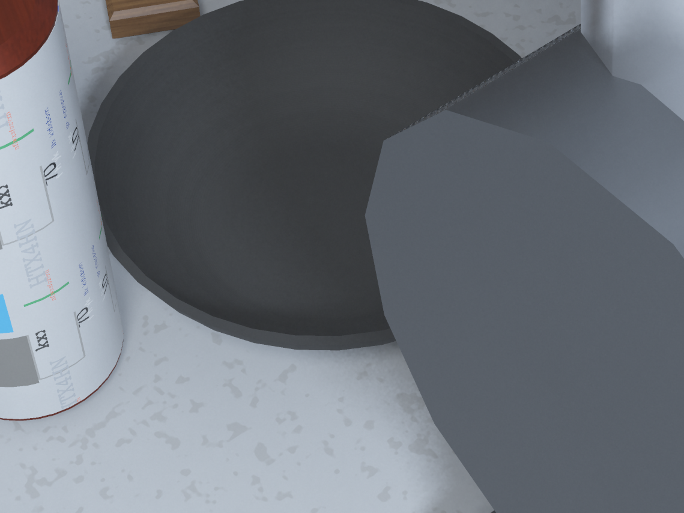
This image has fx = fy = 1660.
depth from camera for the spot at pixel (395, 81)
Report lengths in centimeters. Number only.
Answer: 52.2
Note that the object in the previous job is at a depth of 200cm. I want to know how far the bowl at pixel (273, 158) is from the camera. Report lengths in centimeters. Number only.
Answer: 51.4
